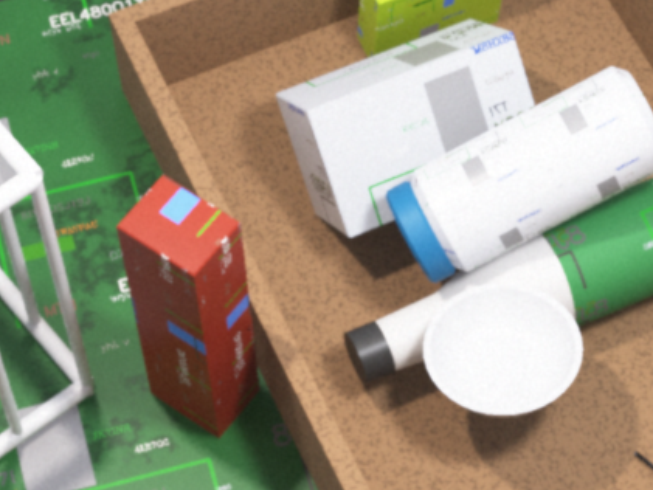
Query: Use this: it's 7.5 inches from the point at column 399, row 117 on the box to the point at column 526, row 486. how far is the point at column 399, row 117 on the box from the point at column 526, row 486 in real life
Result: 7.5 inches
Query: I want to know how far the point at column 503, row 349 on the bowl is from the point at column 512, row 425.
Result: 1.8 inches
